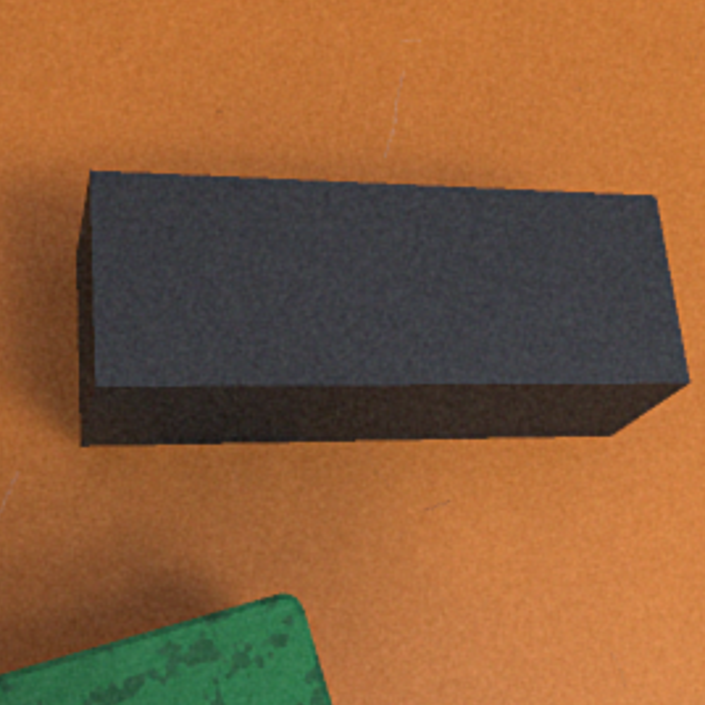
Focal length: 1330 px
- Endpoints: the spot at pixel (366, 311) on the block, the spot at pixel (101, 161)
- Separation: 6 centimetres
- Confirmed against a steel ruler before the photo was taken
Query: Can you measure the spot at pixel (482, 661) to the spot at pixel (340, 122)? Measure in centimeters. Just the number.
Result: 9.9
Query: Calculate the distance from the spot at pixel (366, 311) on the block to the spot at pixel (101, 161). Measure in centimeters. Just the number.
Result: 6
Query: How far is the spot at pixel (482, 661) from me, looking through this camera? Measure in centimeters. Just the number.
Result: 21.5
